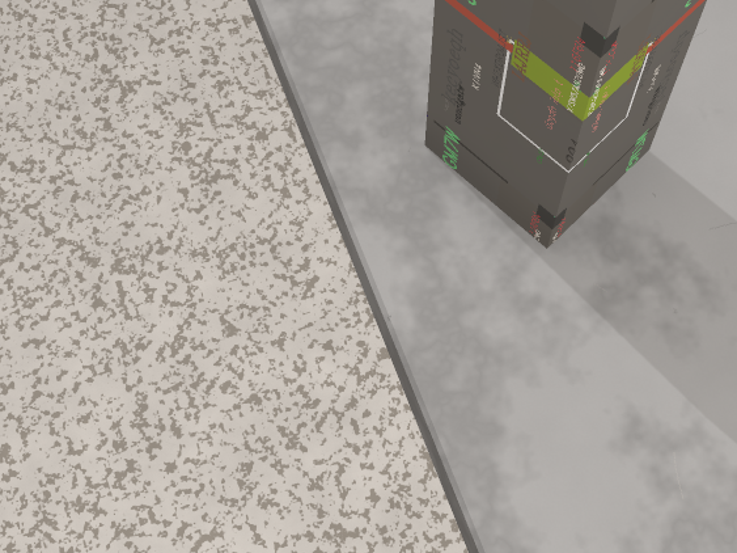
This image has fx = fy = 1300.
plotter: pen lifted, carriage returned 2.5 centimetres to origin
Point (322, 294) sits 137.5 centimetres from the camera.
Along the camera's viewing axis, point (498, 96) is 49 centimetres out.
